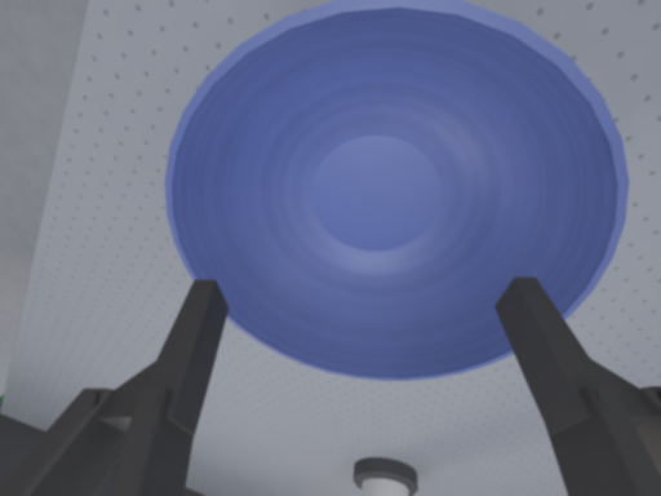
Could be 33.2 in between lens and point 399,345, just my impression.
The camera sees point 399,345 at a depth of 7.9 in.
